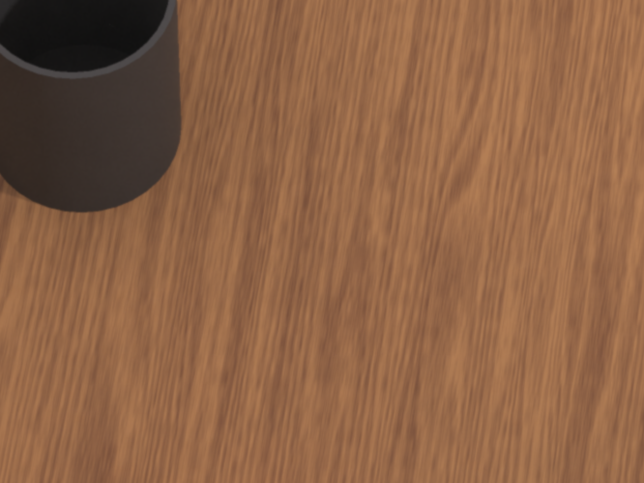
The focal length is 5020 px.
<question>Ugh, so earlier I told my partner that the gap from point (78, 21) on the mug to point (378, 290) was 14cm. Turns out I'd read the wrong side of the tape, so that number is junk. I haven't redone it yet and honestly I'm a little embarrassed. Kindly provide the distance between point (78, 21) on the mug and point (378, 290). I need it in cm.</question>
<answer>18cm</answer>
